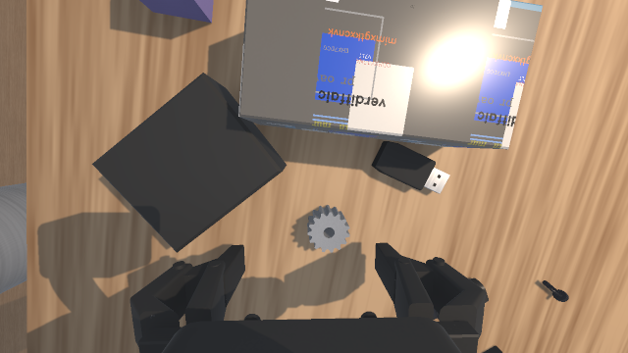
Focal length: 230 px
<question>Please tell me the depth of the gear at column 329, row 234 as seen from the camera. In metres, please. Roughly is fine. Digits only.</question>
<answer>0.13</answer>
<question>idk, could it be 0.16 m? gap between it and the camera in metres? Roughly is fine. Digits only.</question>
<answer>0.13</answer>
